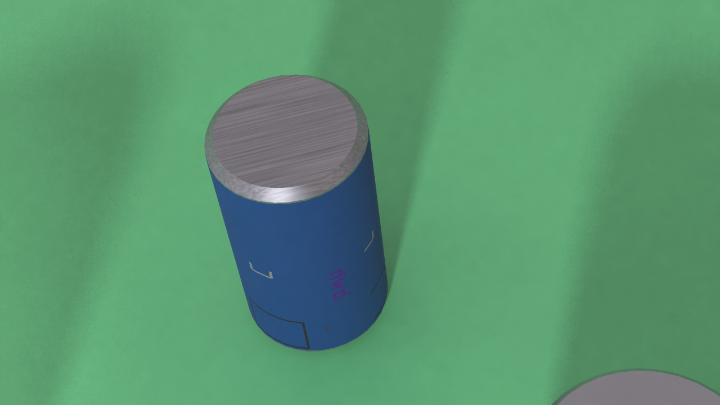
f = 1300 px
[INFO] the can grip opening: 2.5 in.
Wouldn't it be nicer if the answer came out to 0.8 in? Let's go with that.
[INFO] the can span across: 2.5 in.
